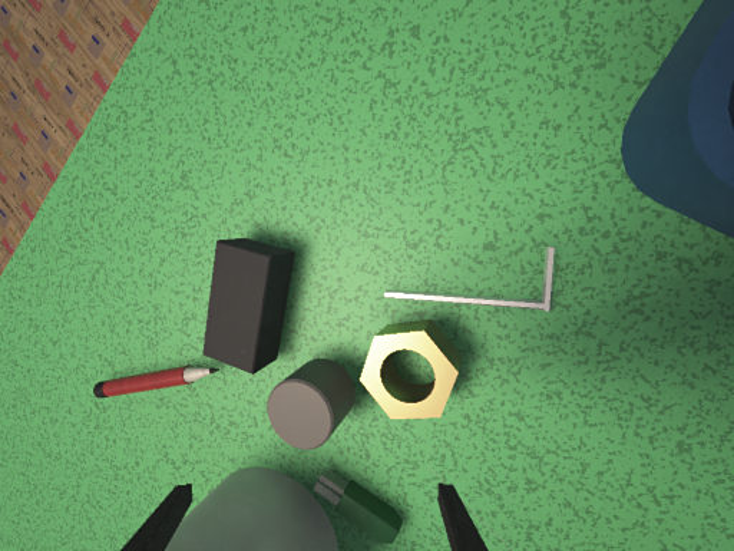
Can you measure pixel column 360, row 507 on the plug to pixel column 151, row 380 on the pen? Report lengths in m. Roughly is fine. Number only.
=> 0.14
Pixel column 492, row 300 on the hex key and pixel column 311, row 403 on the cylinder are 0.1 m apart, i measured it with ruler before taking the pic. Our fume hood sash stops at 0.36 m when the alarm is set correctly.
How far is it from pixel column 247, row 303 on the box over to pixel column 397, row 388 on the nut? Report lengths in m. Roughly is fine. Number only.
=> 0.09
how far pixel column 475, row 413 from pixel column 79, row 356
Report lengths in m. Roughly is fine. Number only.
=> 0.28
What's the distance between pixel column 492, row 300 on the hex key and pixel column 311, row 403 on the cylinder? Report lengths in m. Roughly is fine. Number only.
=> 0.1
